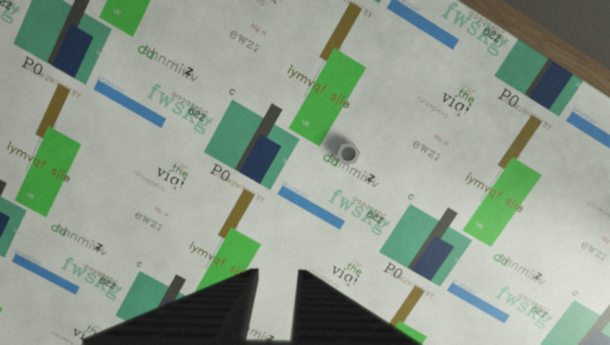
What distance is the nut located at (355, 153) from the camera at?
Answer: 0.331 meters.
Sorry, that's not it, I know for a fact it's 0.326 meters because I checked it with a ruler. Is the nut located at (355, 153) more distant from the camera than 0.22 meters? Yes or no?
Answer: Yes.
